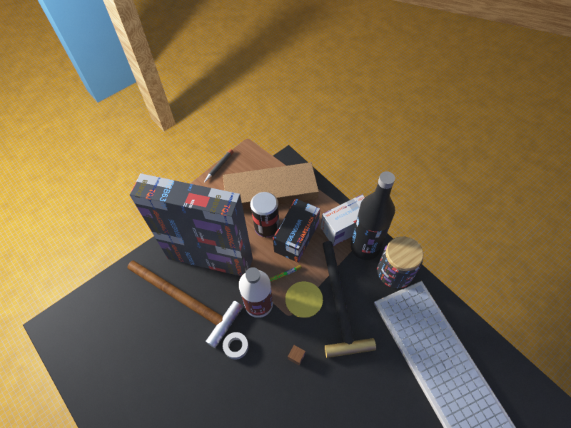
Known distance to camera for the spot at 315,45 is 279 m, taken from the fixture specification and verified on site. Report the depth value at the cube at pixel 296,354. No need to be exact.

94 cm.

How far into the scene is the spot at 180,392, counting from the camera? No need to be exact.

93 cm.

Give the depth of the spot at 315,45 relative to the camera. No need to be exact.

I think there's been a mix-up: it looks like 279 cm, not 279 m.

